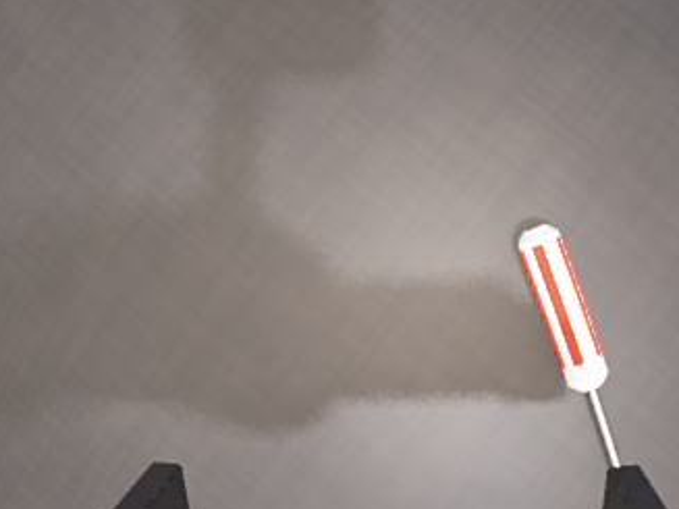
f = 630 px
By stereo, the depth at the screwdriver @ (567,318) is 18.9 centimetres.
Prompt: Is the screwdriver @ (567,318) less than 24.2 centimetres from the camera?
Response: Yep.

